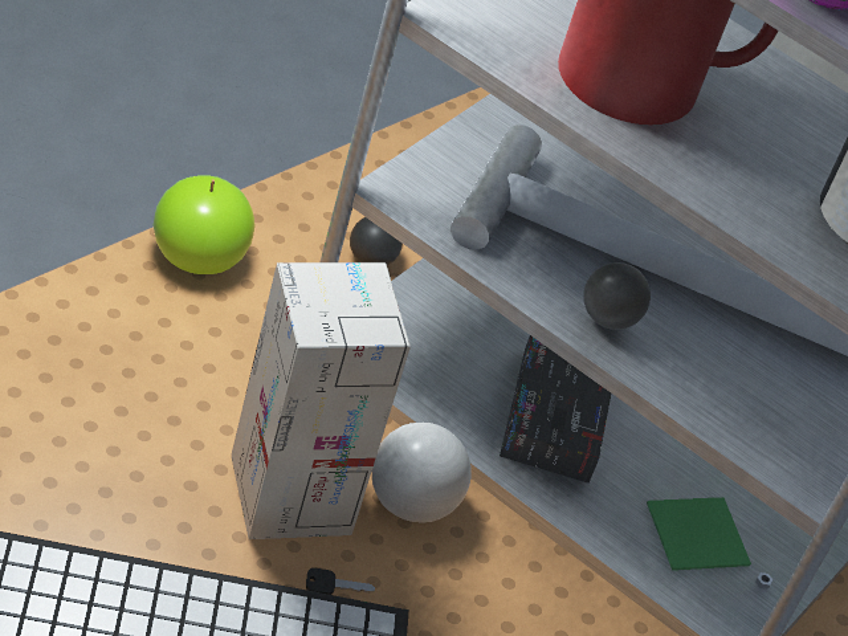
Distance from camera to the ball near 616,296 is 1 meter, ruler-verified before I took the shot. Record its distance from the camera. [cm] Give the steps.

Depth ≈ 100.0 cm (as stated)
There's nothing to calculate: the depth is 100.0 cm.
